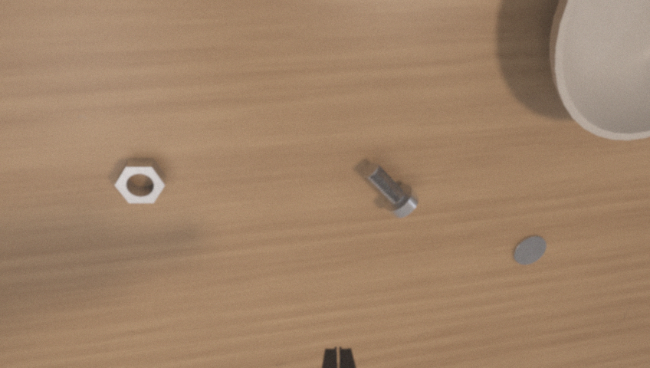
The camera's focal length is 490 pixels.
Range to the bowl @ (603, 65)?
Looks like 21.5 cm.

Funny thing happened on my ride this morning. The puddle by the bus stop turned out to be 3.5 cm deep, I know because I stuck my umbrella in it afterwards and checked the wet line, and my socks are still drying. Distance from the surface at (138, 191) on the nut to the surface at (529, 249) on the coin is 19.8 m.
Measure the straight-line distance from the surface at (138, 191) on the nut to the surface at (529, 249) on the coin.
Roughly 19.8 cm. The 19.8 m figure must have the wrong number or unit.

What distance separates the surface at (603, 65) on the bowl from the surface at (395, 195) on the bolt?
10.7 cm or so.

